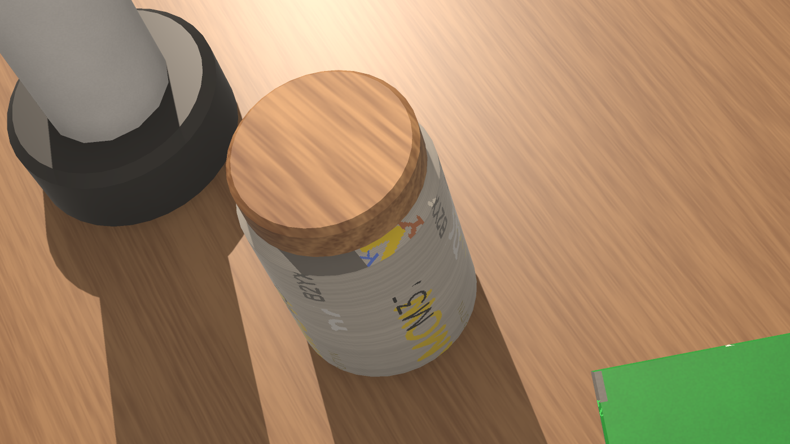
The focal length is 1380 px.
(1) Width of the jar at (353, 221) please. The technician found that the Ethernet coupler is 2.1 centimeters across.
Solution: 6.1 centimeters.
